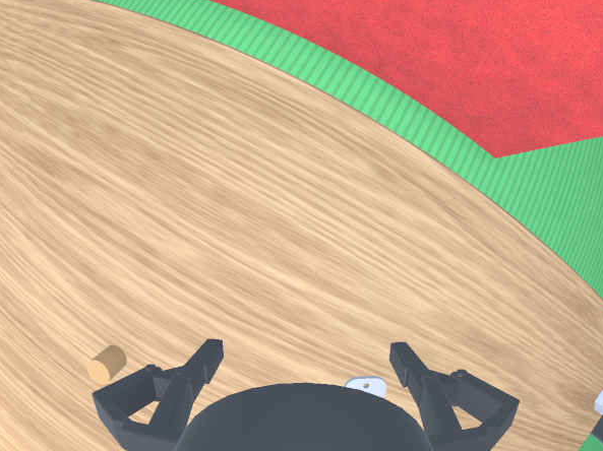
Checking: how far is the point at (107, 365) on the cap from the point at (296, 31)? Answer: about 83.6 cm
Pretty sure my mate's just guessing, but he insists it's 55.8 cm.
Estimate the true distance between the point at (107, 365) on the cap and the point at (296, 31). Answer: about 83.6 cm
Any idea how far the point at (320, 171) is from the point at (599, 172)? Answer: about 126.5 cm
